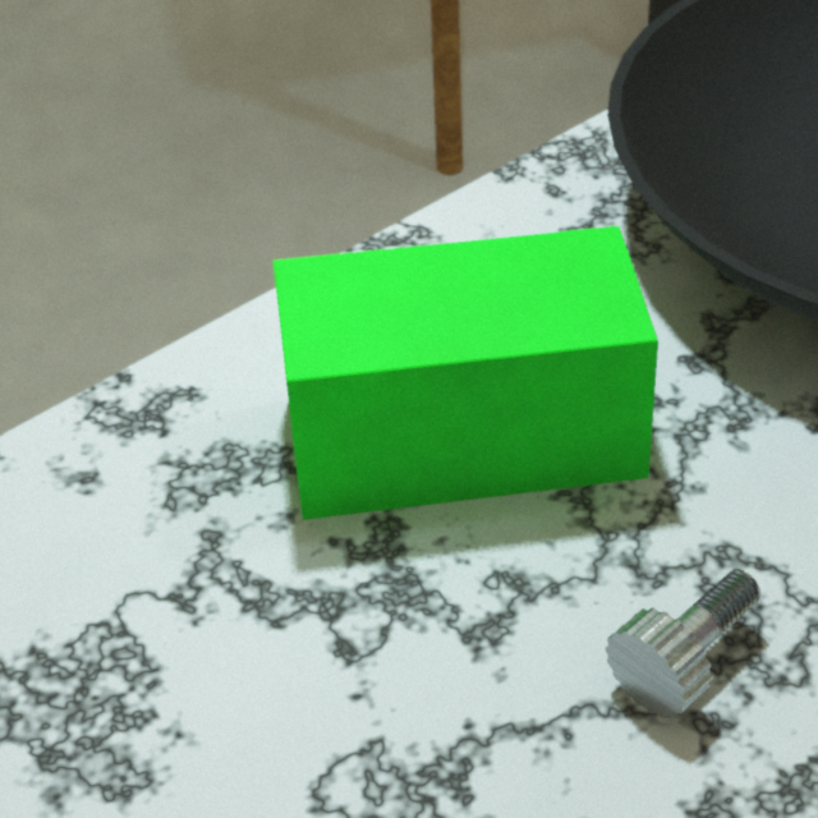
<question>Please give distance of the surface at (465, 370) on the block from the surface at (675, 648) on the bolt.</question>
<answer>6.9cm</answer>
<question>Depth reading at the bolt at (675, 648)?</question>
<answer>32.1cm</answer>
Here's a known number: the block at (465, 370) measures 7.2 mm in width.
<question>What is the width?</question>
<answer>It looks closer to 7.2cm, so I'd double-check that 7.2 mm.</answer>
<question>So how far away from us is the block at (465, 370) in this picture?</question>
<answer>34.7cm</answer>
